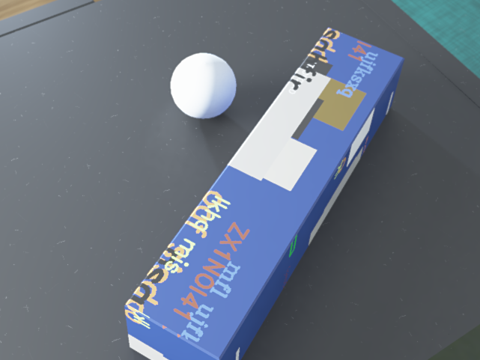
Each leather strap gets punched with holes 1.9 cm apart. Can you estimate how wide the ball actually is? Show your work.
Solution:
Distance ~ 42.7 cm
Opposite edges: (171, 85), (235, 85)
Apparent size = 235 - 171 = 64 px
Focal length ~ 800 px
Actual size = distance * apparent size / focal length = 42.7 * 64 / 800 = 3.4 cm
